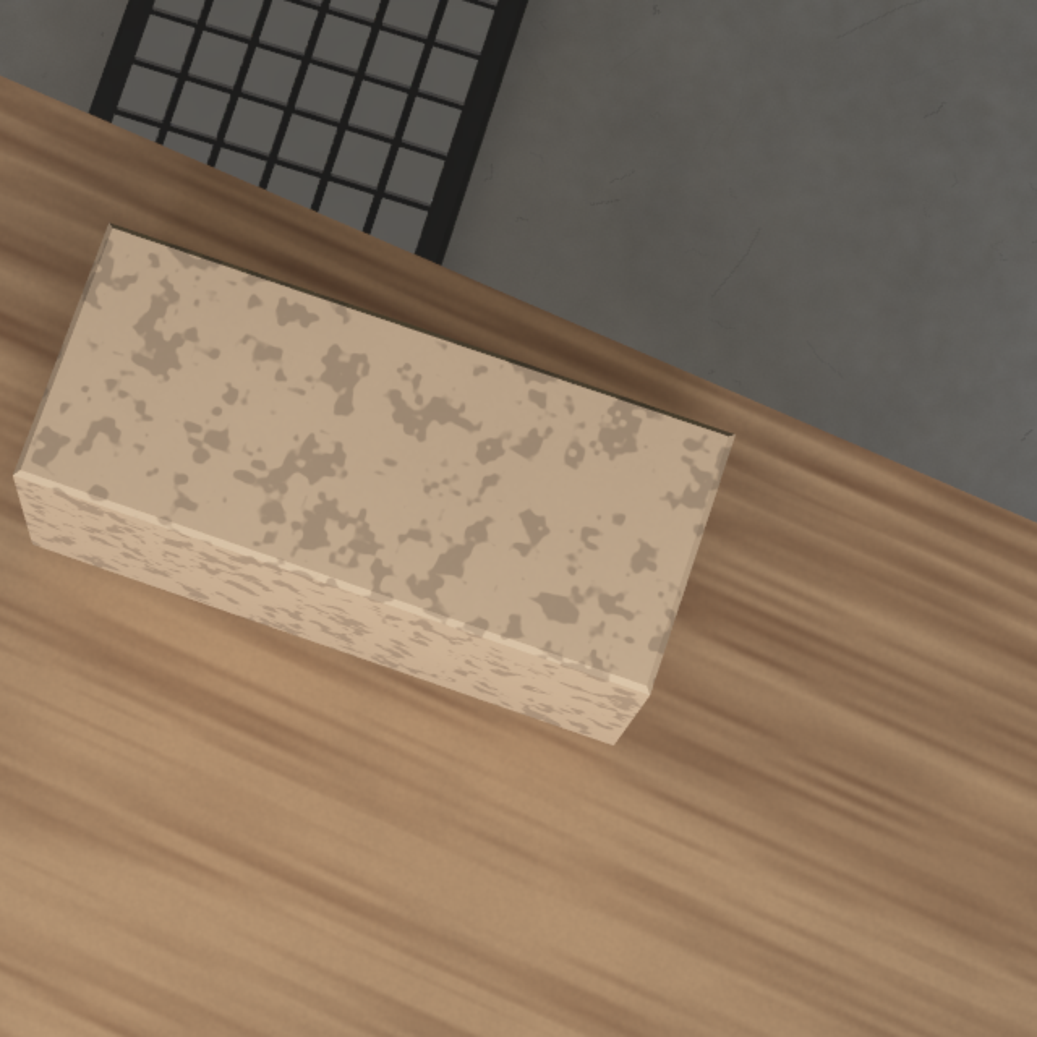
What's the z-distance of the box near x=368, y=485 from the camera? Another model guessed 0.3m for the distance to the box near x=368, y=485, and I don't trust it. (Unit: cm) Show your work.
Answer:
Real span ~ 8.4 cm
Edges: (51, 378), (683, 592)
Span in pixels = sqrt((683 - 51)**2 + (592 - 378)**2) = 667 px
Focal length ~ 3180 px
Depth = focal length * real span / span in pixels = 3180 * 8.4 / 667 = 40.0 cm
